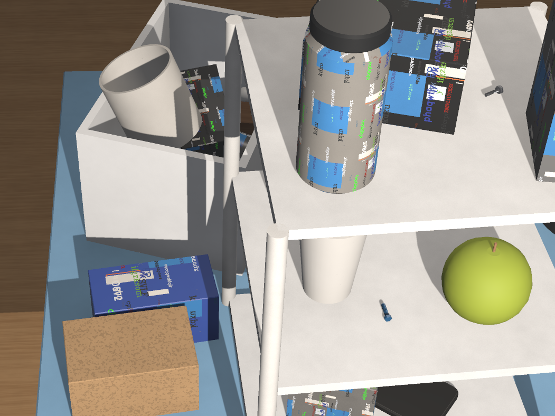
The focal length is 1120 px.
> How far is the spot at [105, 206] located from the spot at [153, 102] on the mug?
I'd say 147 millimeters.
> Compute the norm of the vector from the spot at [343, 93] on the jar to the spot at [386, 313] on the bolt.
My estimate is 297 millimeters.
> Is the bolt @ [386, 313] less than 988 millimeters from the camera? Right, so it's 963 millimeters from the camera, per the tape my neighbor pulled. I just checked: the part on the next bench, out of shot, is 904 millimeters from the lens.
Yes.
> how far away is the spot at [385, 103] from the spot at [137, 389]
394 millimeters
